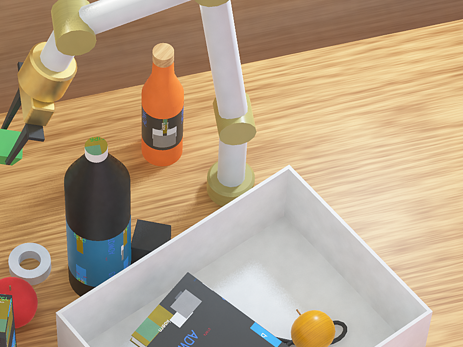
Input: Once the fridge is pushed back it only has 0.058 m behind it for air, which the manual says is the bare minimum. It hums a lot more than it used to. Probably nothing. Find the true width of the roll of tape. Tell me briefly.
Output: I'd estimate 0.06 m.
